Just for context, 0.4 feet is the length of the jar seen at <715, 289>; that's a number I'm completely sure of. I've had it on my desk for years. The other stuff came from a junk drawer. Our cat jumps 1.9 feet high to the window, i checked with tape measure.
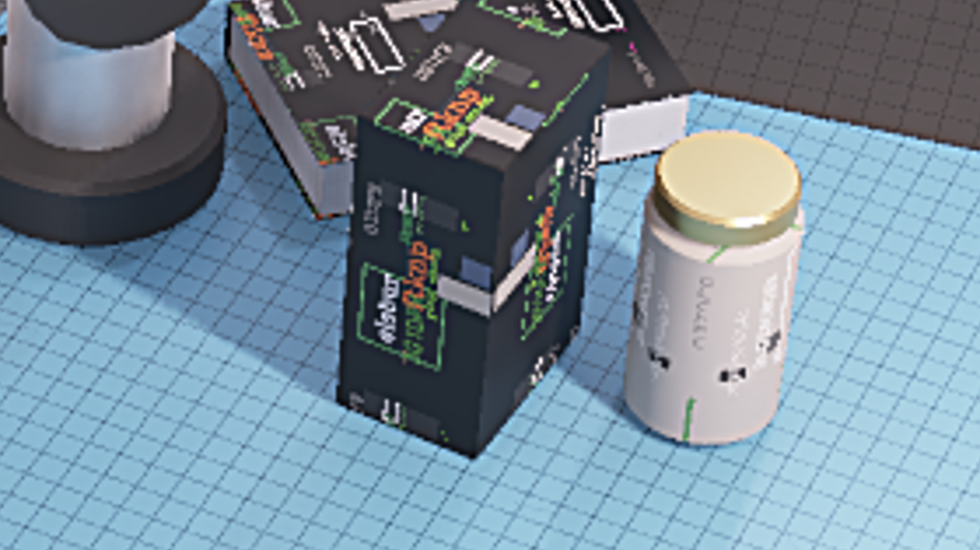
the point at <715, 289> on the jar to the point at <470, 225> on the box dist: 0.3 feet.
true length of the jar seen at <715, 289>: 0.4 feet.
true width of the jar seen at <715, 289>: 0.2 feet.
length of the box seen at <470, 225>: 0.6 feet.
